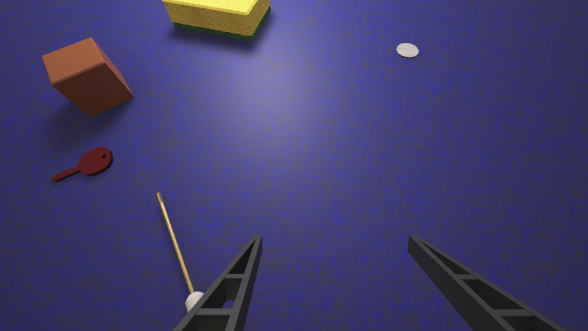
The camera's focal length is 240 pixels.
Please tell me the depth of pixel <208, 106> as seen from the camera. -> The depth is 0.247 m.
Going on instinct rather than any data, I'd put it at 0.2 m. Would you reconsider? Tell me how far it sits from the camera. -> Estimated at 0.247 m.
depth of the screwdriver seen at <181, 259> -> About 0.171 m from the camera.
